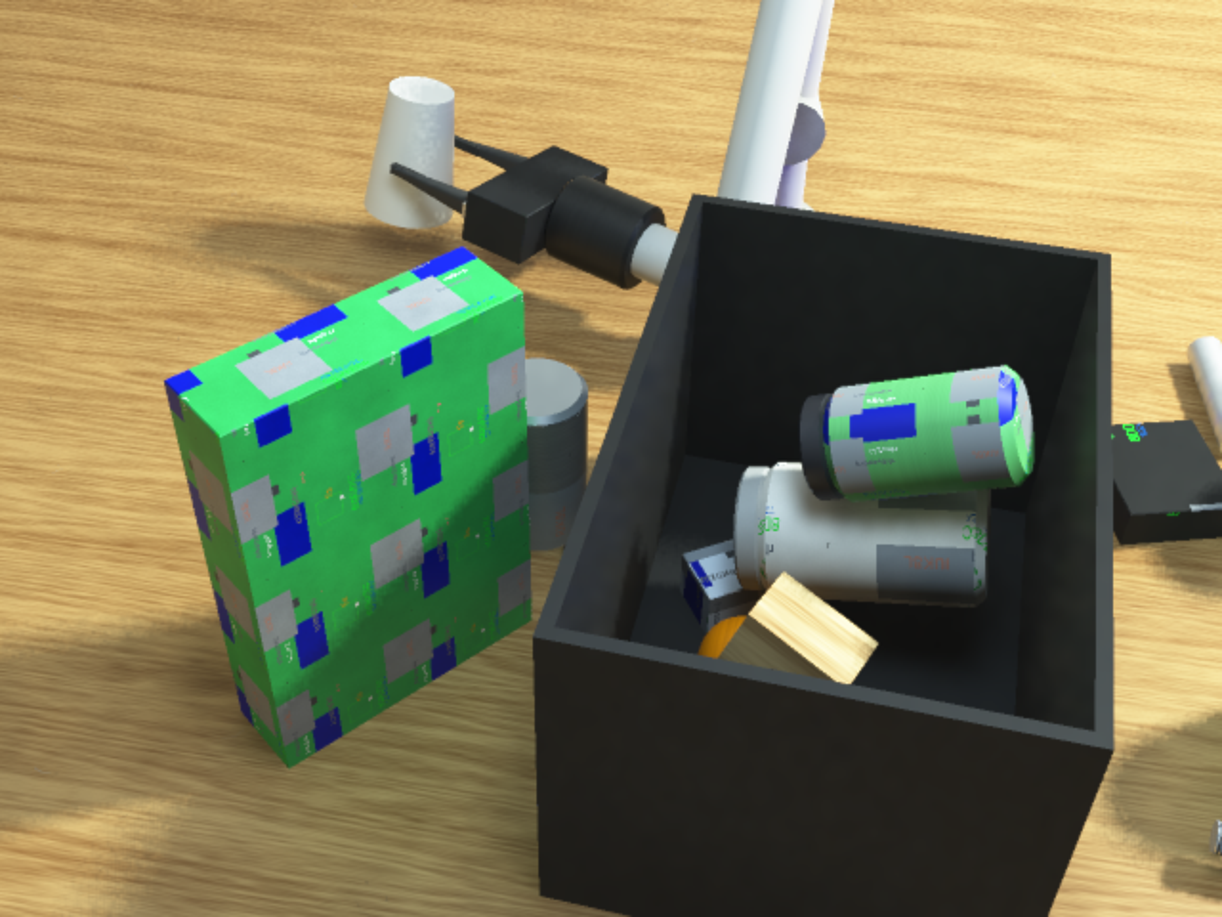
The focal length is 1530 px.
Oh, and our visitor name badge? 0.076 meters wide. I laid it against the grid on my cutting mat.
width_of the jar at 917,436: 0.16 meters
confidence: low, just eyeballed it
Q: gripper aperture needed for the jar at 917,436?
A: 0.065 meters
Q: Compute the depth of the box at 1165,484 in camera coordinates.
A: 1.059 meters
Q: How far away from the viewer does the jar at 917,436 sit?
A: 0.834 meters
